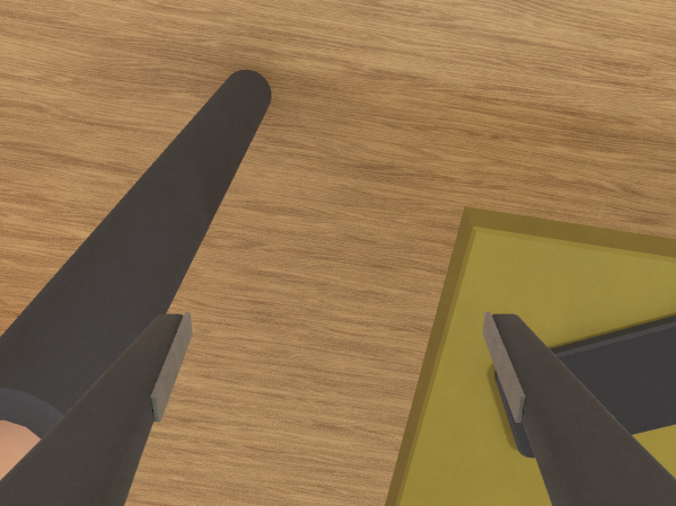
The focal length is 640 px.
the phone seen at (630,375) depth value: 13.5 inches
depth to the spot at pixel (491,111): 46.5 inches
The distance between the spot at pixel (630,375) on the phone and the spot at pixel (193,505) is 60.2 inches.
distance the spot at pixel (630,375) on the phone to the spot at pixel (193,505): 60.2 inches
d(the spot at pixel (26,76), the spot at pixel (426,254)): 32.9 inches
